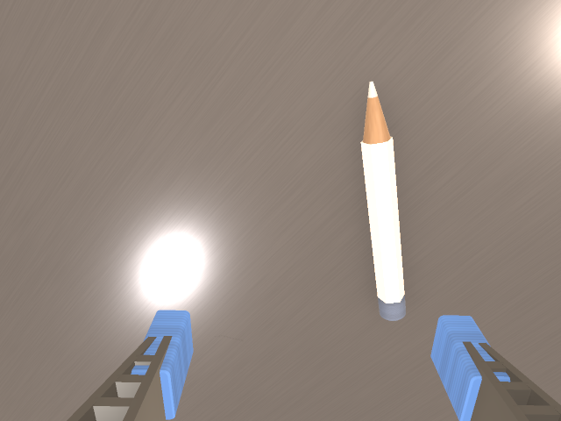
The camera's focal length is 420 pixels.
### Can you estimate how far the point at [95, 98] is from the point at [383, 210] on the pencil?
107 mm

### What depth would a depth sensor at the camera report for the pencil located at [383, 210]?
144 mm

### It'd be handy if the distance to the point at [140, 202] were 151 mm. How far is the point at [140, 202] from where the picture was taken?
160 mm

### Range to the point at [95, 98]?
144 mm

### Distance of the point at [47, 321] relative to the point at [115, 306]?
35 mm

